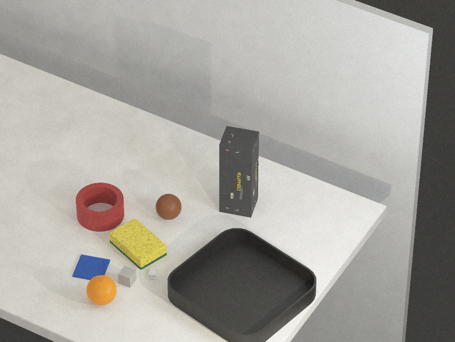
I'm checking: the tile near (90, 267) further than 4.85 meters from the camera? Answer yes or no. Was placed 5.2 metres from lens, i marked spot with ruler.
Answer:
yes
